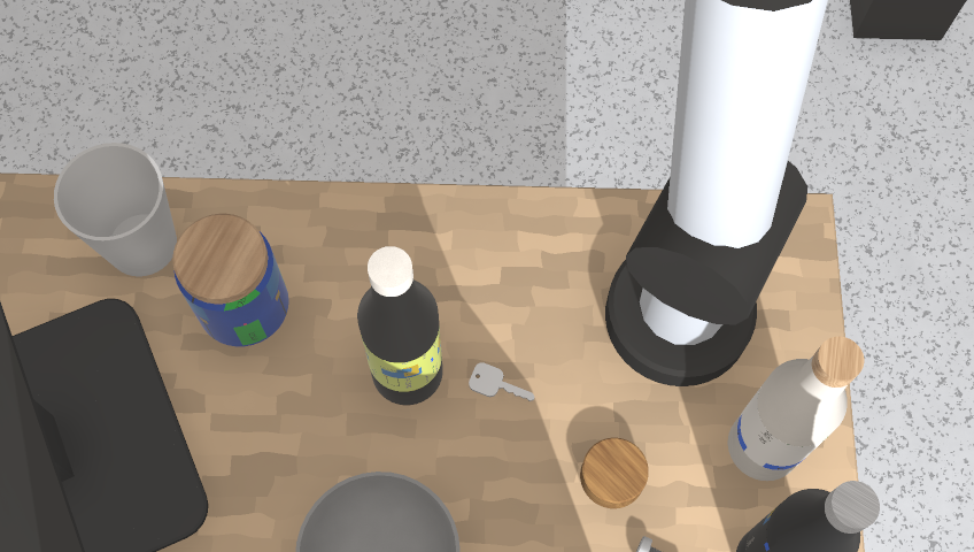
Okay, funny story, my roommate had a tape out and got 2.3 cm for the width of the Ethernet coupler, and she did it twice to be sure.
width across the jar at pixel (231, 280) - 7.4 cm.
